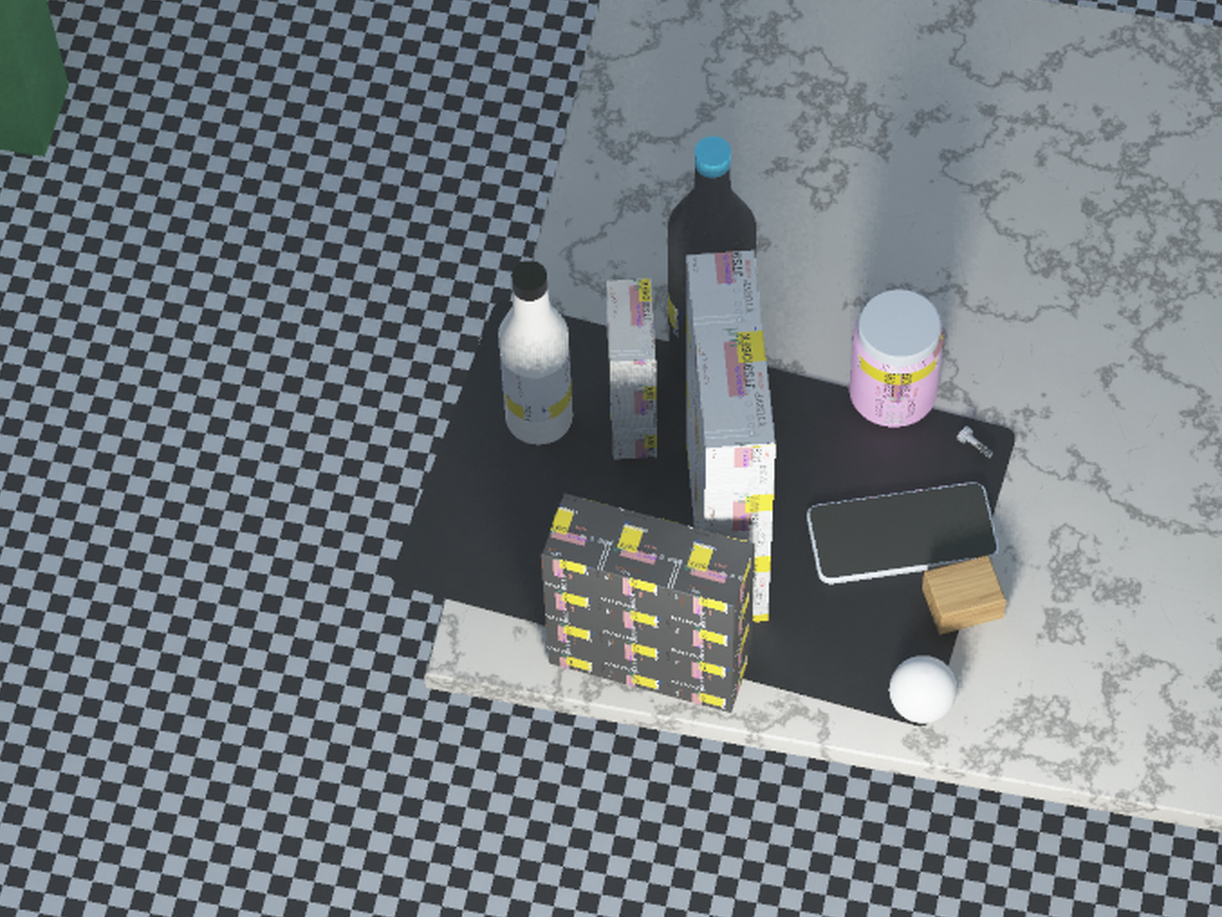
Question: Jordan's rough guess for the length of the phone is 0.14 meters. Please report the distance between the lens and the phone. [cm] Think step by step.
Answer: True span ≈ 15.7 cm
Endpoints: (812, 545), (991, 520)
Span in pixels = sqrt((991 - 812)^2 + (545 - 520)^2) = 181 px
Focal length ≈ 3560 px
Distance = focal length * true span / span in pixels = 3560 * 15.7 / 181 = 308.8 cm
